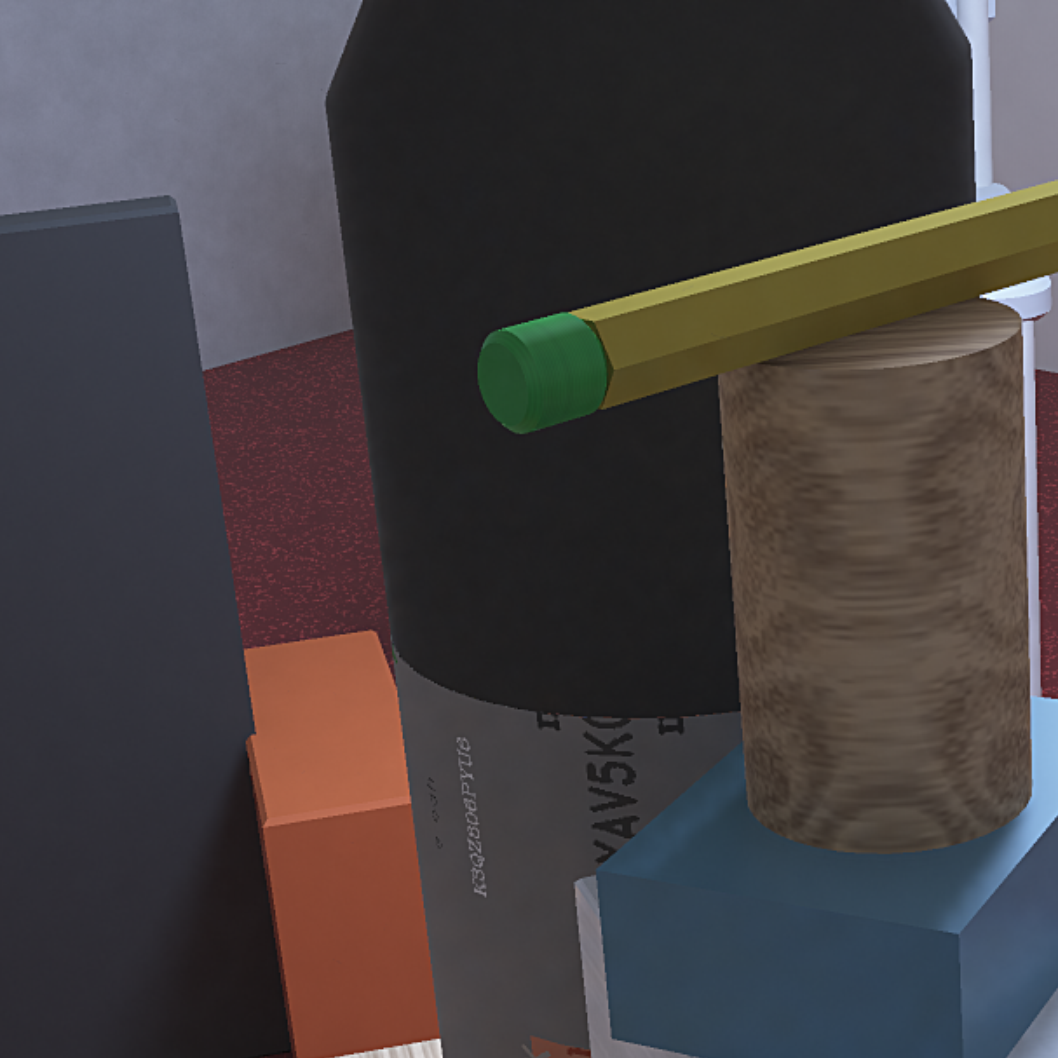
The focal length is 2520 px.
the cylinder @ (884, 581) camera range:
25.8 cm.
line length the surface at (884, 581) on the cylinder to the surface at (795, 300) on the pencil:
3 cm.
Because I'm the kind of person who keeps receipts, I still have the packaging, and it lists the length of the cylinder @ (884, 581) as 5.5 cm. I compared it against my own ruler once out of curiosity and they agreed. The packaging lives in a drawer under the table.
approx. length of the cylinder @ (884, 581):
5.5 cm.
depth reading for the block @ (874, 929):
25.5 cm.
